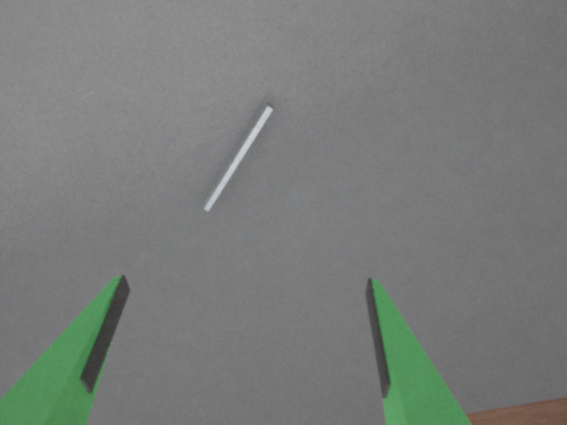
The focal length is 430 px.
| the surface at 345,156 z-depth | 8.8 inches |
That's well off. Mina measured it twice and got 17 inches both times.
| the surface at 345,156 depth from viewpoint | 17 inches |
